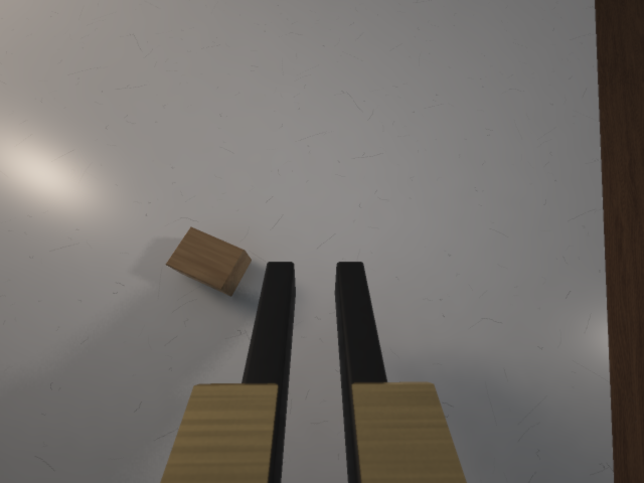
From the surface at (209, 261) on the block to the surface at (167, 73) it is 158 millimetres.
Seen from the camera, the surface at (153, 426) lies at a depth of 123 millimetres.
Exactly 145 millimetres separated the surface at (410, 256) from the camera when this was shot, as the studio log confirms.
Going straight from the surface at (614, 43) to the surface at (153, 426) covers 2427 millimetres.
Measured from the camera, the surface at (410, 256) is 145 millimetres away.
